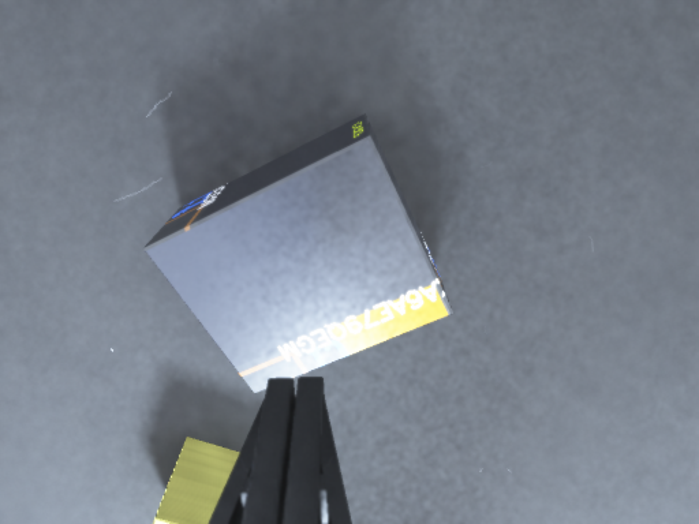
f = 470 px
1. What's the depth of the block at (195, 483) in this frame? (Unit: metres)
0.176 meters
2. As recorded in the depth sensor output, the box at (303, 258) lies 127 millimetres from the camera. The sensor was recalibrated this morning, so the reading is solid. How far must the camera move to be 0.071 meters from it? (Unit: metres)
0.056 meters
